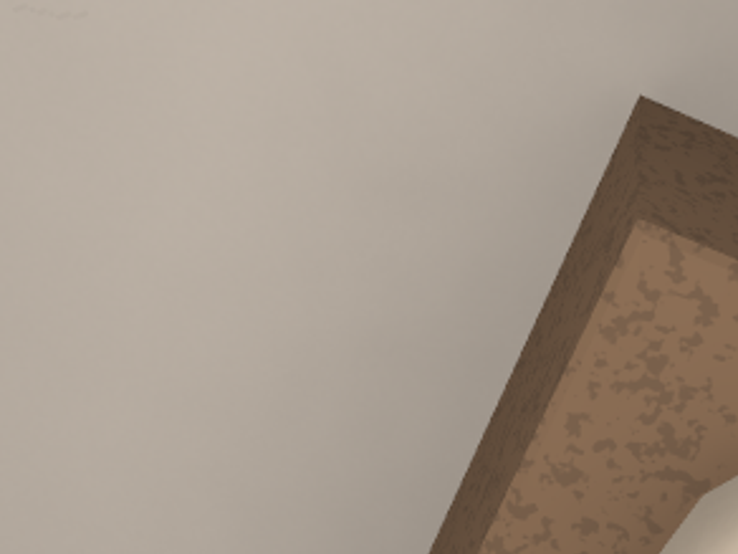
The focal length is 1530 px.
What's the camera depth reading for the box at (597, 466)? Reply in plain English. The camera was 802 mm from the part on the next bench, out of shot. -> Somewhere near 128 mm.
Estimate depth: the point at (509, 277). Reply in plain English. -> Maybe 160 mm.
